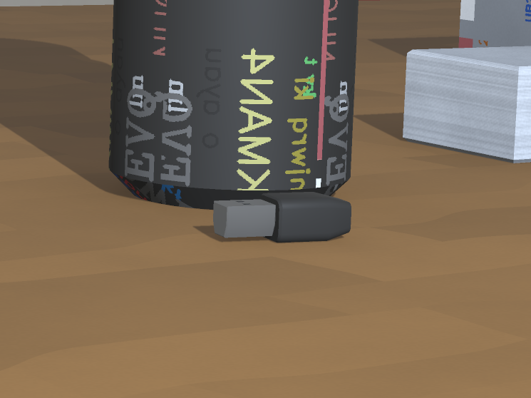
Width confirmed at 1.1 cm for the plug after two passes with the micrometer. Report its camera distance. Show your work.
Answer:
Real size ≈ 1.1 cm (as stated)
Endpoints: (282, 192), (282, 242)
Size in pixels = 242 - 192 = 50 px
Focal length ≈ 2470 px
Depth = focal length × real size / size in pixels = 2470 × 1.1 / 50 = 54.3 cm
